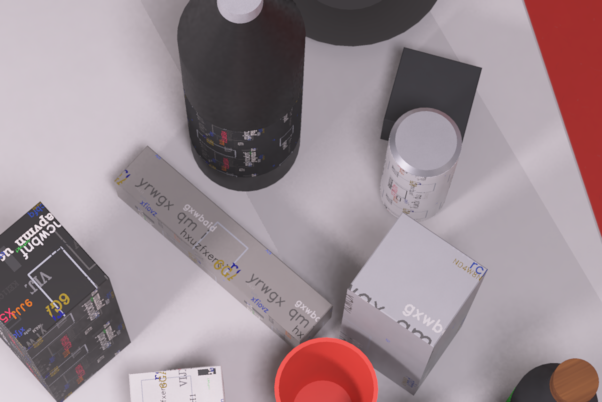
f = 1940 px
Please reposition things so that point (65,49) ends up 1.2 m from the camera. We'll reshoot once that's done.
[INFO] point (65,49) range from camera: 1.6 m
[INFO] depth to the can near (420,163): 1.4 m
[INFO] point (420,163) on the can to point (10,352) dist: 0.4 m
